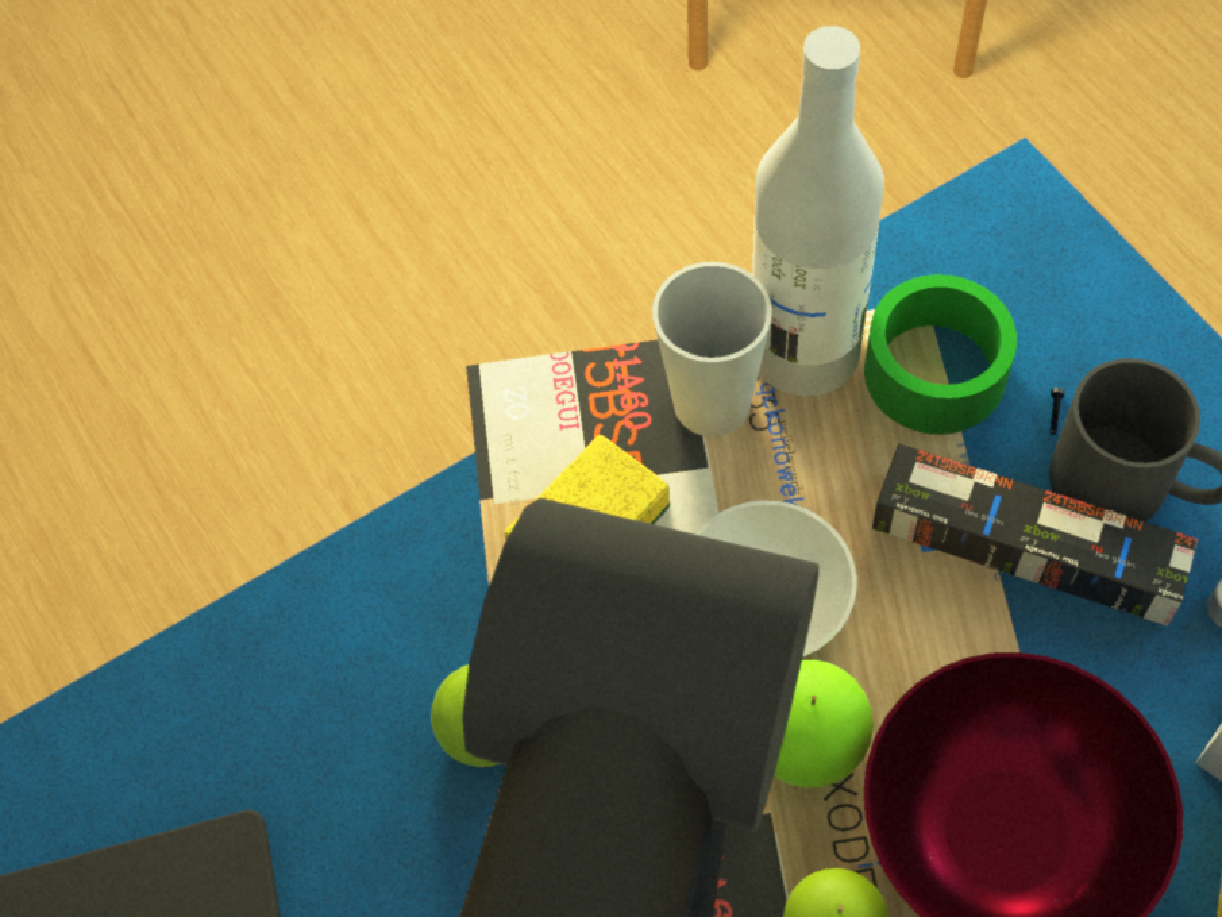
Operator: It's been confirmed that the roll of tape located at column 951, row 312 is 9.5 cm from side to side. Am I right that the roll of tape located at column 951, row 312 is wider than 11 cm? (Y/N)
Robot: N
